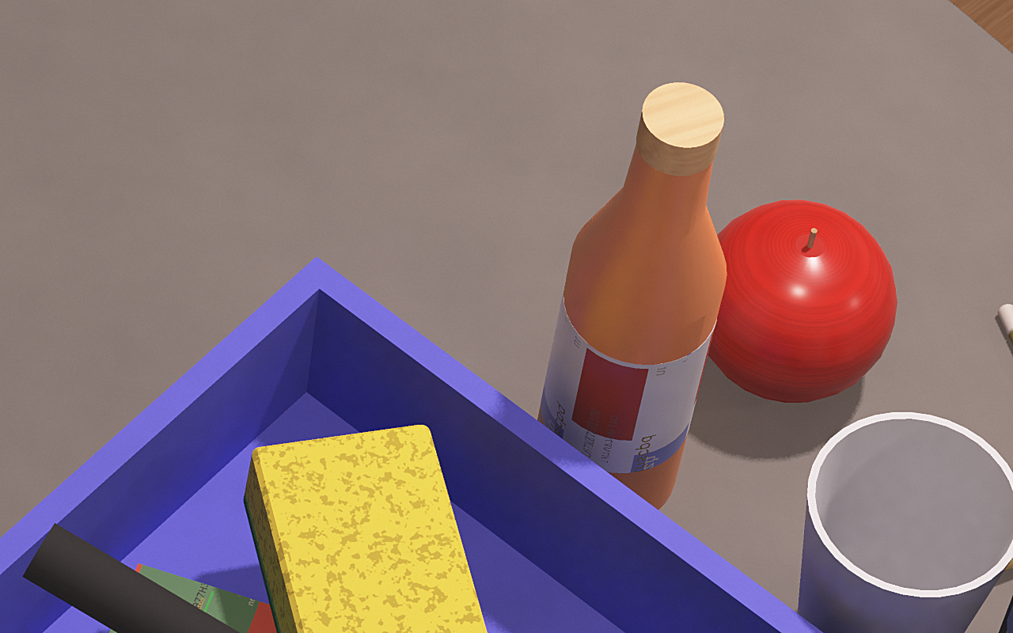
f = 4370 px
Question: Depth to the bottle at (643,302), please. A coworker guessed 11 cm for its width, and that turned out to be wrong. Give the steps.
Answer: Real span ≈ 5.9 cm
Endpoints: (567, 270), (718, 307)
Apparent span = √((718 − 567)² + (307 − 270)²) = 155 px
Distance = focal length × real span ÷ apparent span = 4370 × 5.9 ÷ 155 = 166.3 cm
